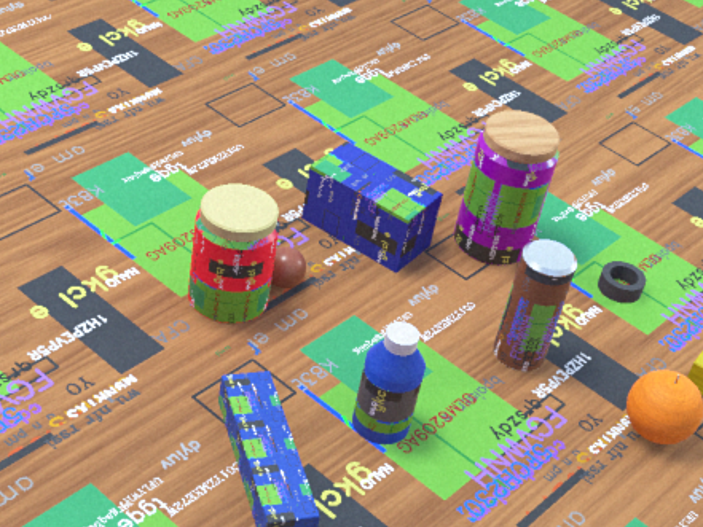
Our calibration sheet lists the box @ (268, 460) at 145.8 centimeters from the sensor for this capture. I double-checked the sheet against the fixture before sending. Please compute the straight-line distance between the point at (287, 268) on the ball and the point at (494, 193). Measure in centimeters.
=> 28.6 centimeters
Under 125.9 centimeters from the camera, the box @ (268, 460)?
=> No
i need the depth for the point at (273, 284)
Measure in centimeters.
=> That's 172.8 centimeters.
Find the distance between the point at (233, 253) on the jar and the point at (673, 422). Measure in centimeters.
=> I get 54.2 centimeters.
